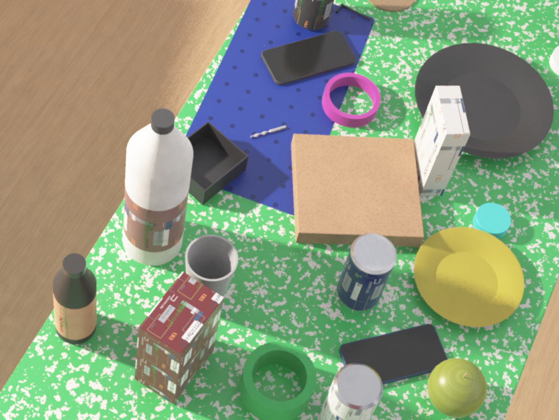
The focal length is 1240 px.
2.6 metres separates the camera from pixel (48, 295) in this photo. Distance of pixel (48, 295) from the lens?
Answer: 2.6 metres
